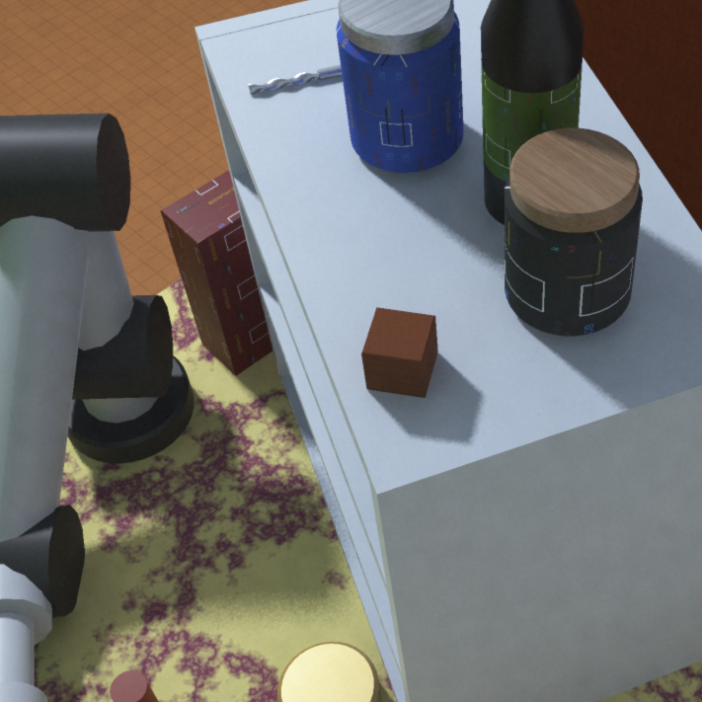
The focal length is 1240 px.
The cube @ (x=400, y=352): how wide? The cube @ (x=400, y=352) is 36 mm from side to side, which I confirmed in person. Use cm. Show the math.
Physical span = 3.6 cm, as given
No estimate is needed, so the answer is 3.6 cm.
